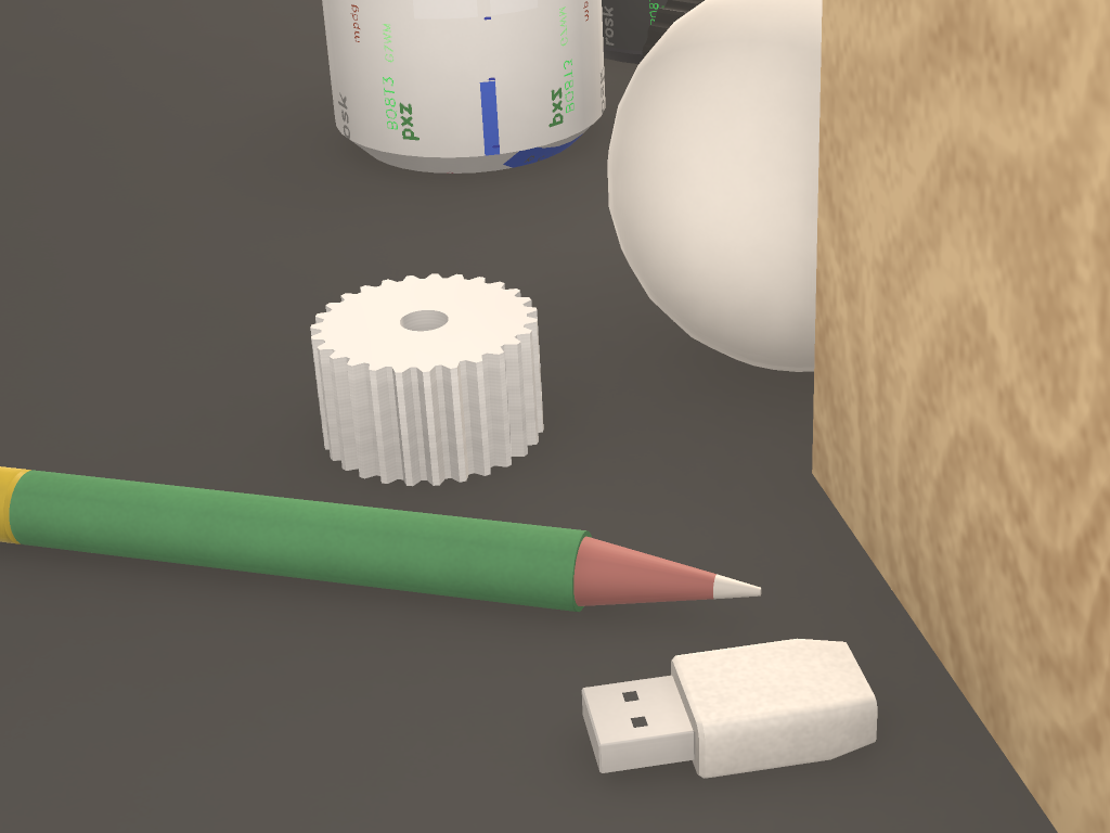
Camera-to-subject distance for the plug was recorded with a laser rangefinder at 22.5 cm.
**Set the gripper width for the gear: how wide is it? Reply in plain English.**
The gear measures 3.6 cm across.

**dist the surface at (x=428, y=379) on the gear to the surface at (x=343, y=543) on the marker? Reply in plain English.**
Taking depth into account, the surface at (x=428, y=379) on the gear and the surface at (x=343, y=543) on the marker are 3.4 cm apart.

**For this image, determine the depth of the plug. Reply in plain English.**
Relative to the camera, the plug sits at a depth of 22.5 cm.

